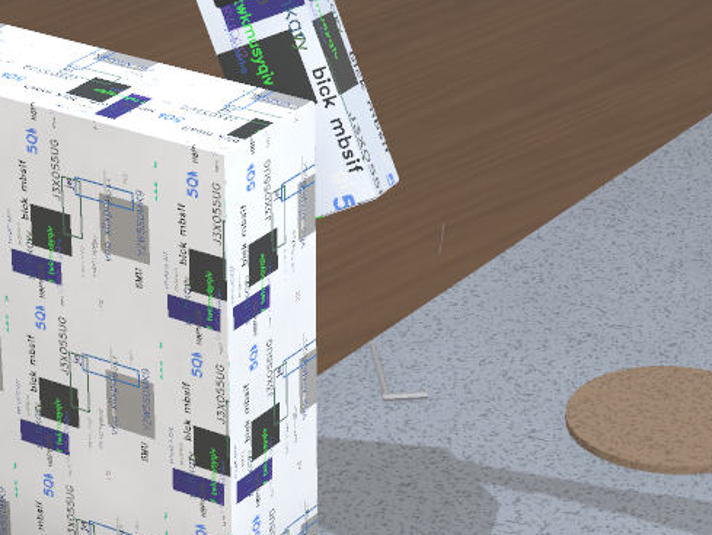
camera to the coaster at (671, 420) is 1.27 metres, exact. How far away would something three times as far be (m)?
That comes to 3.81 metres.
